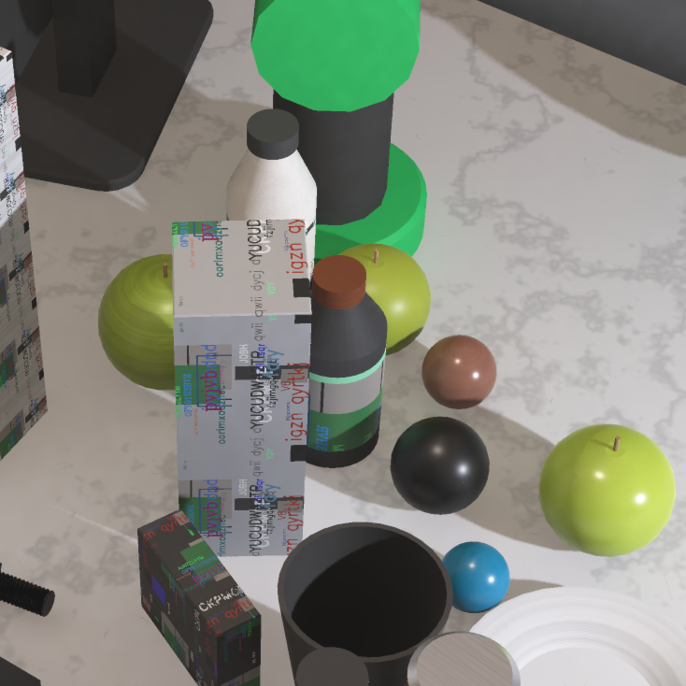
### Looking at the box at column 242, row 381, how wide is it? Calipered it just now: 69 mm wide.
The stated value is 69 mm.

